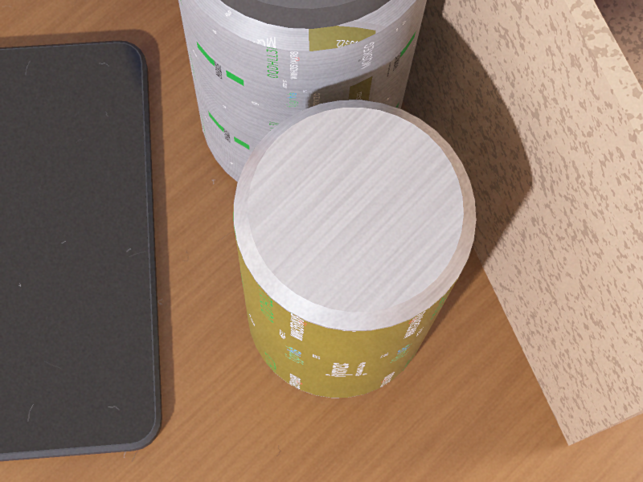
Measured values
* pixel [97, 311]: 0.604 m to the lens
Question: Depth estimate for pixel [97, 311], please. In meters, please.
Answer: It's 0.604 m.

